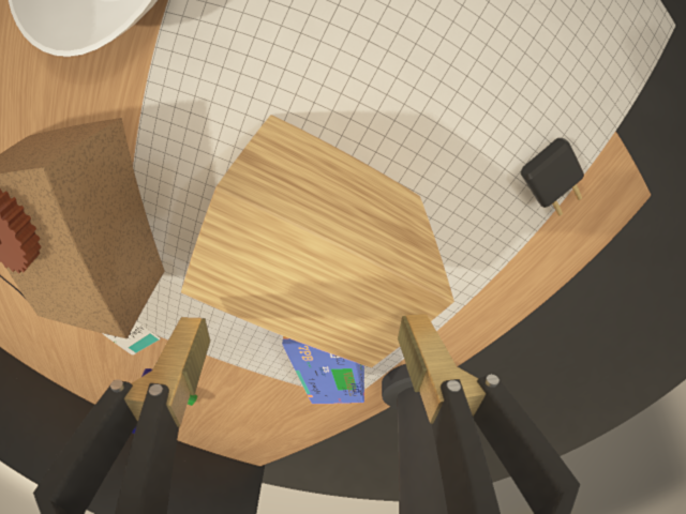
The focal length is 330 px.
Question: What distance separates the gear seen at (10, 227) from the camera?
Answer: About 10.9 centimetres.

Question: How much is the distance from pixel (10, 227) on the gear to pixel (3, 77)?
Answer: About 15 centimetres apart.

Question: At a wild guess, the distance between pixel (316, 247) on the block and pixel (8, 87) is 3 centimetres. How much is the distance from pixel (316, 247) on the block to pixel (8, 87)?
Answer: Around 27.9 centimetres.

